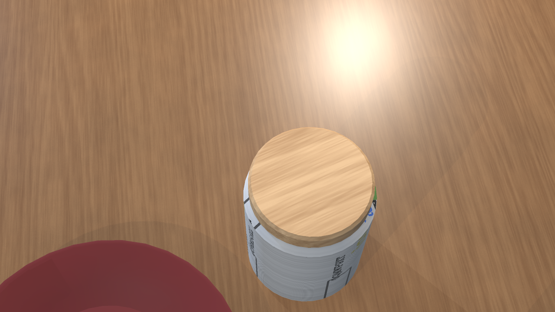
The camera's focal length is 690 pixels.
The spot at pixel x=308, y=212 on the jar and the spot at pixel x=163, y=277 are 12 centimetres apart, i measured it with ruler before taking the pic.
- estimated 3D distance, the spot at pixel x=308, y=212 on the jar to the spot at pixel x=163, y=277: 12 centimetres.
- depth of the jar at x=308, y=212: 34.7 centimetres.
